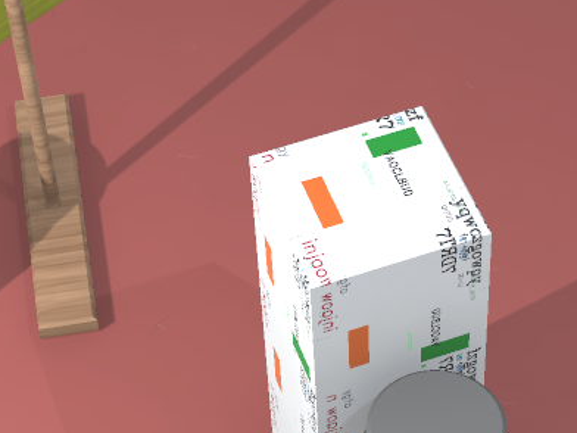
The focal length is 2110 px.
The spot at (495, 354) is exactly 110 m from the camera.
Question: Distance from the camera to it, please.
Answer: Roughly 105.9 cm. The 110 m figure must have the wrong number or unit.

